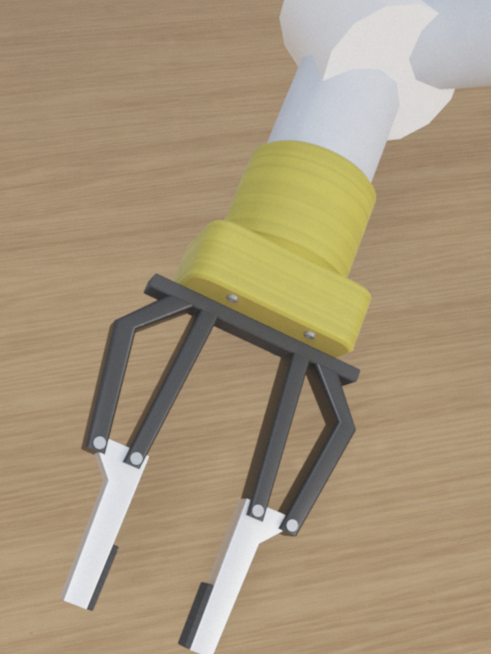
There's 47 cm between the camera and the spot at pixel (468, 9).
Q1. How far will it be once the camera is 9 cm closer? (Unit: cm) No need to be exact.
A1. 38

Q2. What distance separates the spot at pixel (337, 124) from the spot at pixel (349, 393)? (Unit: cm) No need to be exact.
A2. 27

